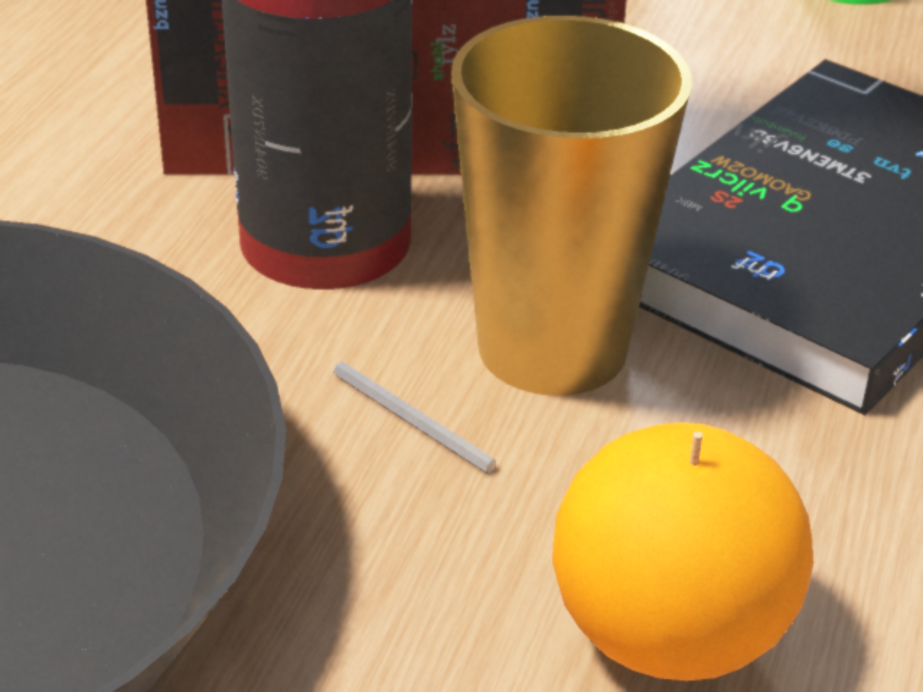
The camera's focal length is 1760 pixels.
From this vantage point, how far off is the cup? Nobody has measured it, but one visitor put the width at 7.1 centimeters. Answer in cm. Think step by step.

Physical span ≈ 6.5 cm
Opposite edges: (462, 180), (657, 227)
Span in the image = √((657 − 462)² + (227 − 180)²) = 201 px
Depth = focal length × physical span ÷ span in the image = 1760 × 6.5 ÷ 201 = 56.9 cm
